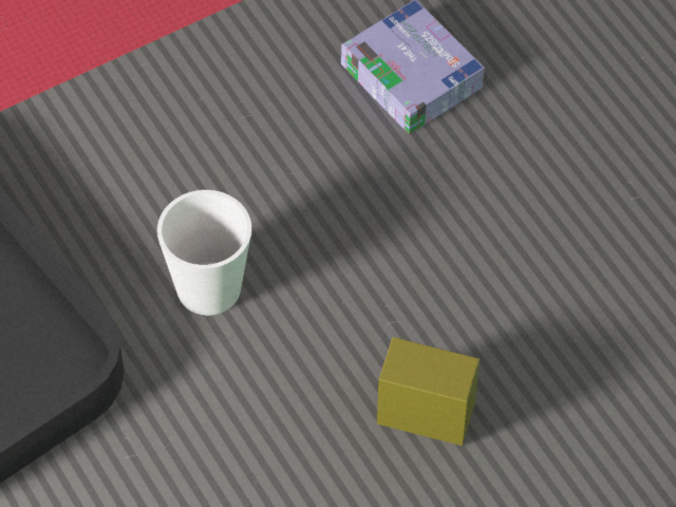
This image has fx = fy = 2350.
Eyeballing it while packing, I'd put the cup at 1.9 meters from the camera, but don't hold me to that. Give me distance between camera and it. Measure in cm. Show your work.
True size: about 6.1 cm
Edges: (163, 252), (246, 252)
Size in pixels = 246 - 163 = 83 px
Distance = focal length * true size / size in pixels = 2350 * 6.1 / 83 = 172.7 cm
